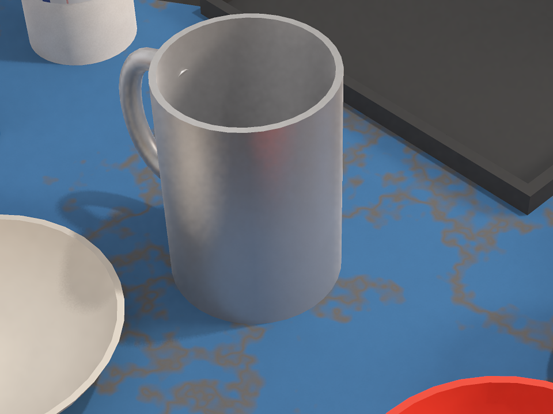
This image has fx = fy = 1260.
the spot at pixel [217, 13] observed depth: 0.701 m
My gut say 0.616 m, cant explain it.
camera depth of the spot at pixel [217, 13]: 0.701 m
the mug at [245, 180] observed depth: 0.487 m
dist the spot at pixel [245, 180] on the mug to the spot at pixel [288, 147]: 0.022 m
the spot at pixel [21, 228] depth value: 0.559 m
